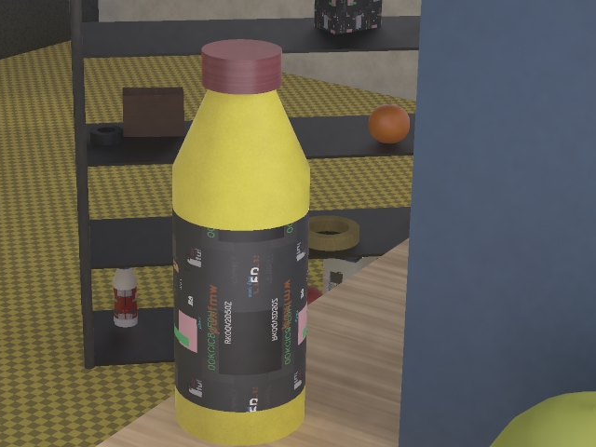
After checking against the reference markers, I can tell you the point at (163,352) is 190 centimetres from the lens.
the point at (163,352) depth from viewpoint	190 centimetres
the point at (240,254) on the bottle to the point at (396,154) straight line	144.5 centimetres
